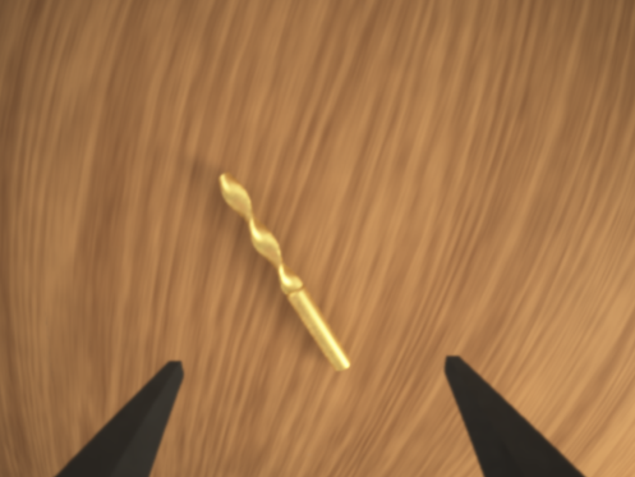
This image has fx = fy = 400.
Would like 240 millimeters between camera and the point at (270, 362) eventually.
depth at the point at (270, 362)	199 millimeters
